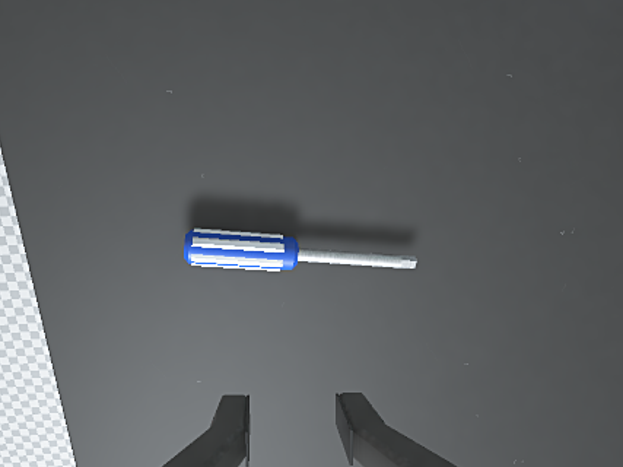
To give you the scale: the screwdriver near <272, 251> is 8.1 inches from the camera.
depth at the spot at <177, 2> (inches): 7.2
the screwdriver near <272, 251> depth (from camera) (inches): 8.1
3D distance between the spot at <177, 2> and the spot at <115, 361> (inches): 6.8
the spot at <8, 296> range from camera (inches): 27.2
